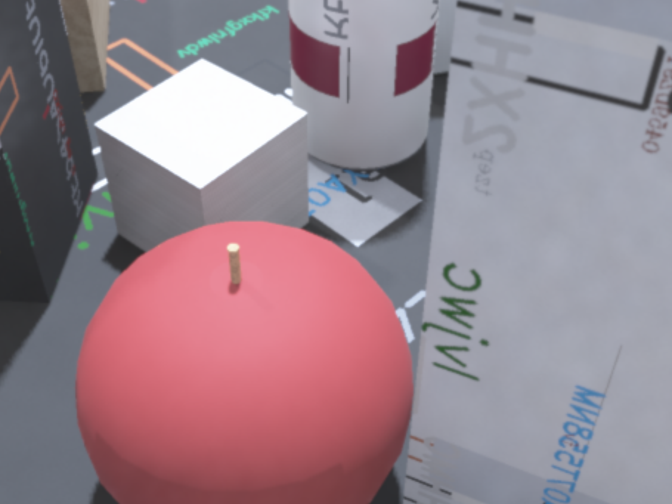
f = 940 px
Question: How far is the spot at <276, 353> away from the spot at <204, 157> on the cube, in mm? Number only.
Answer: 104

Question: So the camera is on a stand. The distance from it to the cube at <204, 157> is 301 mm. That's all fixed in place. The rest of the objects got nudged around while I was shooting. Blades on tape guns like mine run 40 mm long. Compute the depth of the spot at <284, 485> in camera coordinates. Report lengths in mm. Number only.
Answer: 211

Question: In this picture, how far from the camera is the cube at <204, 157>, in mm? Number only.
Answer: 301

